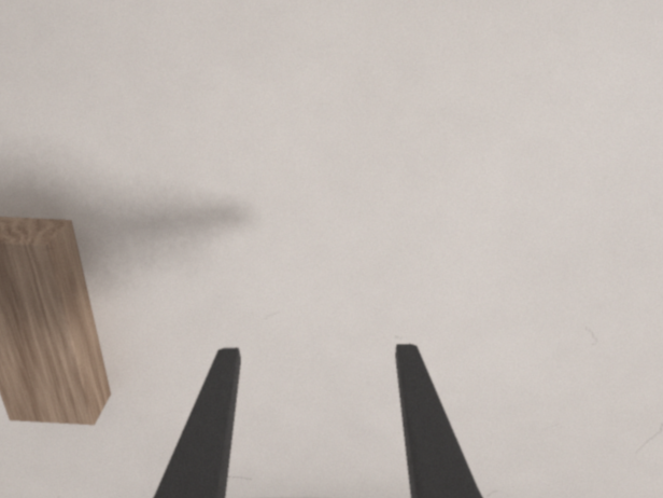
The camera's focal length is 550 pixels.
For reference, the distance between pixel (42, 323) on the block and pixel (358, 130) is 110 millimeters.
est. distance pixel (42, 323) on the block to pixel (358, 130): 110 millimeters
